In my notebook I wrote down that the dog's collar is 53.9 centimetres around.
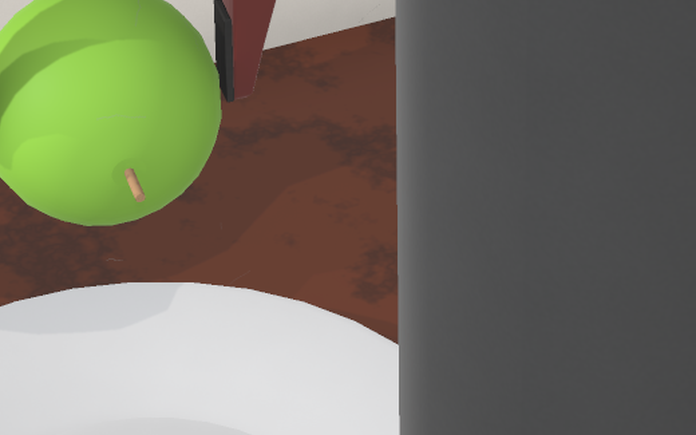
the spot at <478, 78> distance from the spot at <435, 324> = 4.5 centimetres
